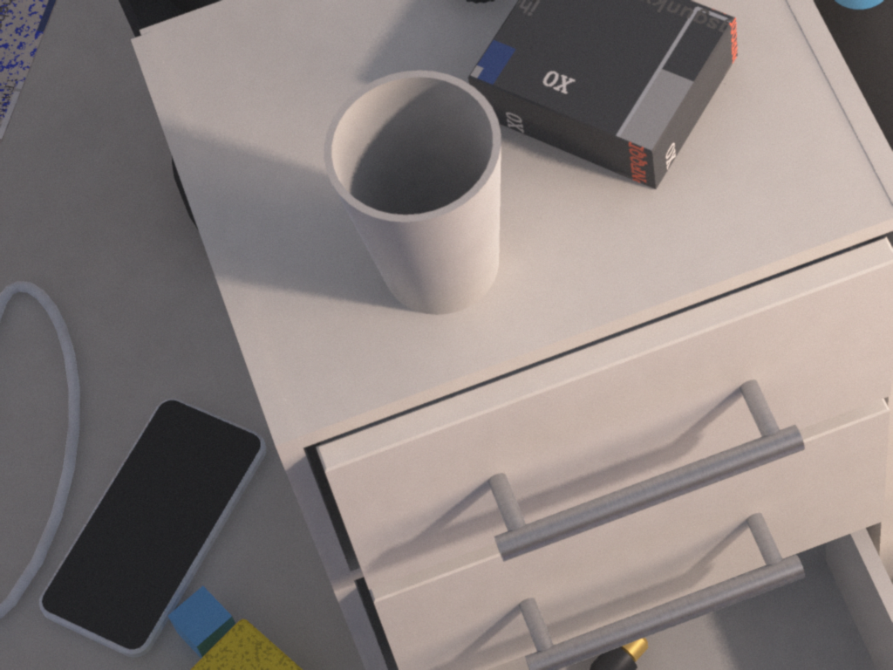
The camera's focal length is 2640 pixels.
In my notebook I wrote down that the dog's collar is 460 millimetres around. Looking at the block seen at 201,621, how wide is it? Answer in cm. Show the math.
Depth ≈ 140.3 cm
Endpoints: (183, 638), (219, 604)
Apparent size = sqrt((219 - 183)^2 + (638 - 604)^2) = 50 px
Real size = depth * apparent size / focal length = 140.3 * 50 / 2640 = 2.7 cm
